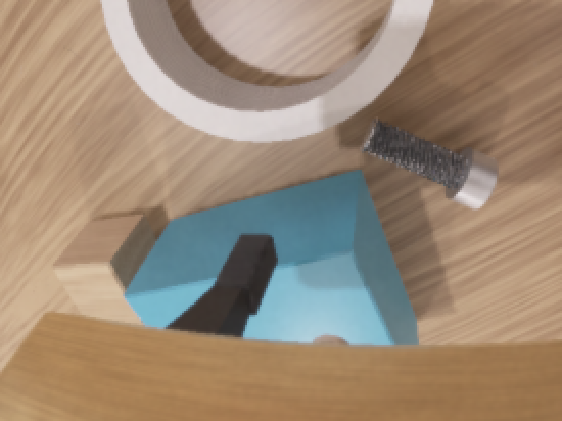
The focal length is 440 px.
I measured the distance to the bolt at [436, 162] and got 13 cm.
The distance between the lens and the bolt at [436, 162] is 13 cm.
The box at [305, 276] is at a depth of 12.1 cm.
